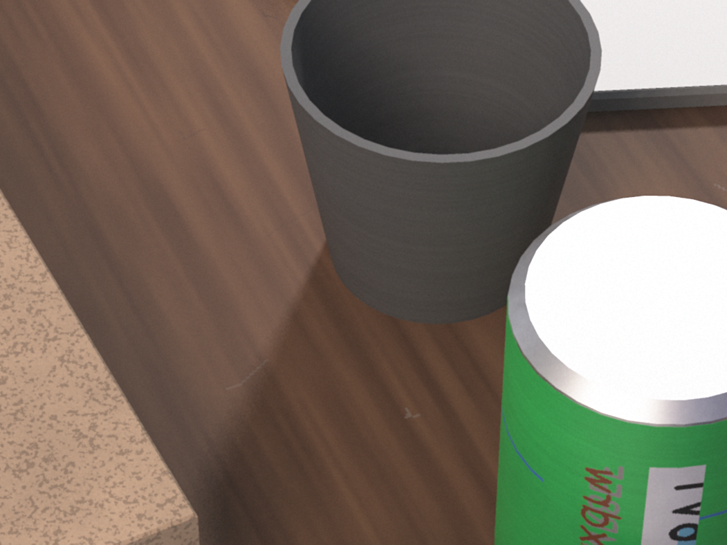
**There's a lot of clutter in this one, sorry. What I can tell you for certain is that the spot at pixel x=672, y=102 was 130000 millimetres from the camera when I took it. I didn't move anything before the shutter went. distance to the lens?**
That 130000 millimetres doesn't fit this picture. I'd estimate 939 millimetres.

